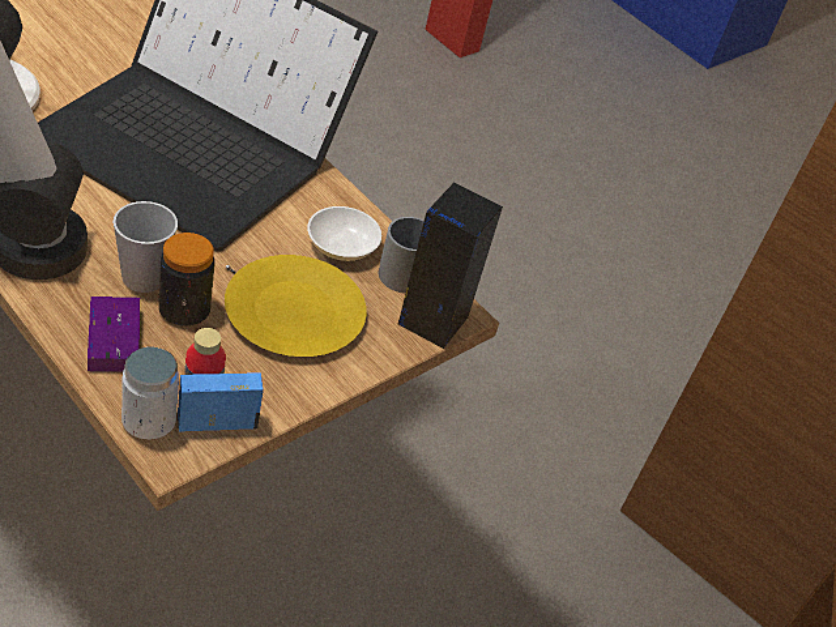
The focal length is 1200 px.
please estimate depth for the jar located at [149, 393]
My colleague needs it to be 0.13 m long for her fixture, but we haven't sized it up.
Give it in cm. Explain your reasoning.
Physical span ≈ 10.6 cm
Edges: (150, 348), (150, 438)
Span in the image = 438 - 348 = 90 px
Depth = focal length * physical span / span in the image = 1200 * 10.6 / 90 = 141.3 cm
